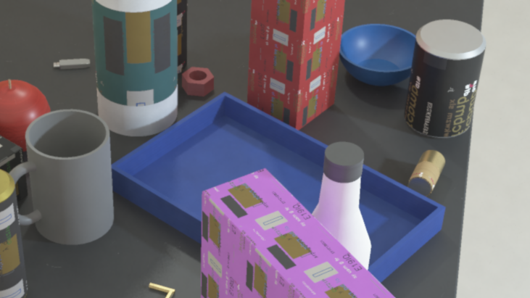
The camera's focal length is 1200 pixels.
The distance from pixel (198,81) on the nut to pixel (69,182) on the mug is 0.291 meters.
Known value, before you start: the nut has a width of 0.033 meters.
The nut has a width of 0.033 meters.
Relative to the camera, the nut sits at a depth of 1.272 meters.
